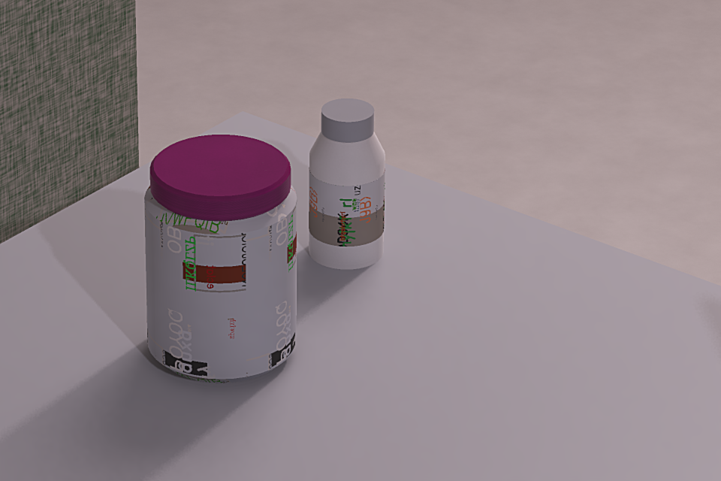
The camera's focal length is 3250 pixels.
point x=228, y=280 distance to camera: 5.6 ft
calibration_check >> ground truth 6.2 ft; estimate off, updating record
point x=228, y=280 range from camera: 6.2 ft
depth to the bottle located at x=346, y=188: 6.6 ft
